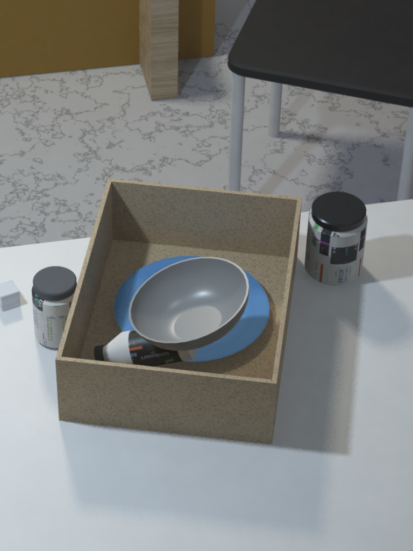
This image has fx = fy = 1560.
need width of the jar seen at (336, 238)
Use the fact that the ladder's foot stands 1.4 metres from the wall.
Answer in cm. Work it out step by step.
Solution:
Depth ≈ 237.2 cm
Edge pixels: (307, 235), (364, 241)
Apparent size = √((364 - 307)² + (241 - 235)²) = 57 px
Physical size = depth · apparent size / focal length = 237.2 · 57 / 1560 = 8.7 cm
